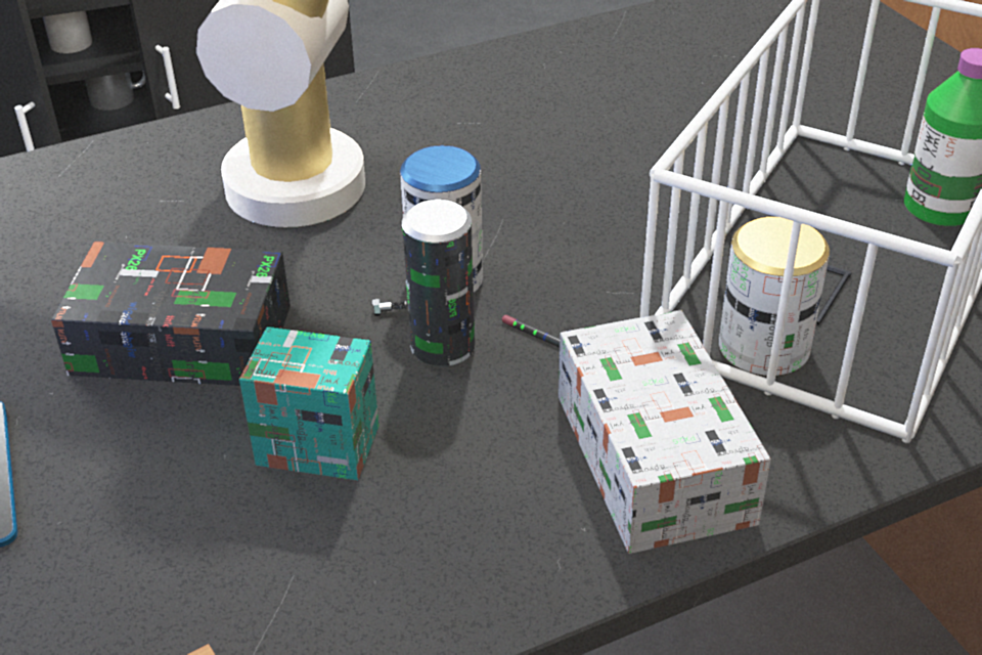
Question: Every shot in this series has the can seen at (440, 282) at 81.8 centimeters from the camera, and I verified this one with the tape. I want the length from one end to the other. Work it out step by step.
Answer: Depth ≈ 81.8 cm (as stated)
Edges: (435, 200), (443, 367)
Size in the image = √((443 - 435)² + (367 - 200)²) = 167 px
Focal length ≈ 1300 px
Physical size = depth × size in the image / focal length = 81.8 × 167 / 1300 = 10.5 cm
